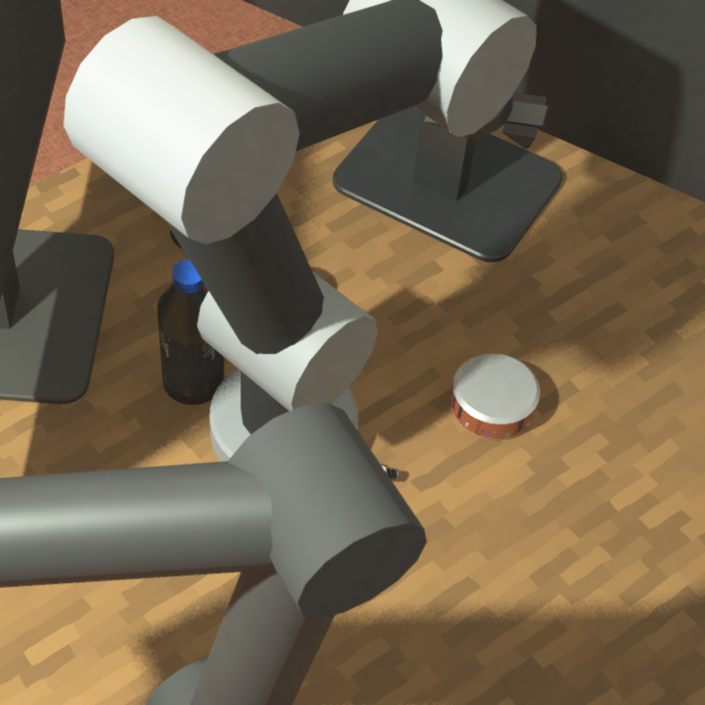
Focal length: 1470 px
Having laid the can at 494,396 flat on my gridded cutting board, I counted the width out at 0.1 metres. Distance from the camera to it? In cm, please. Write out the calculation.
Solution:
True size = 10.0 cm, as given
Edge pixels: (452, 384), (536, 407)
Size in the image = sqrt((536 - 452)**2 + (407 - 384)**2) = 87 px
Distance = focal length * true size / size in the image = 1470 * 10.0 / 87 = 169.0 cm
